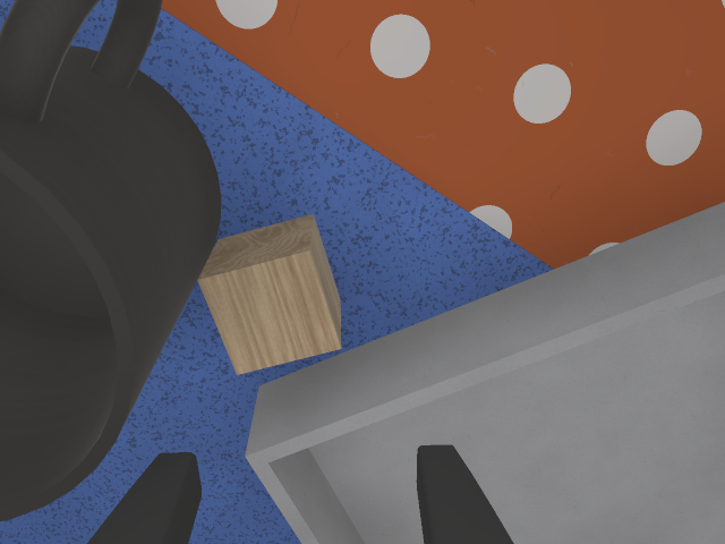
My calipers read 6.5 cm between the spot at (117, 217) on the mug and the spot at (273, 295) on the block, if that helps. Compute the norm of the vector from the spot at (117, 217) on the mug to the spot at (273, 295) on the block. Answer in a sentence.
You said it's 6.5 cm.
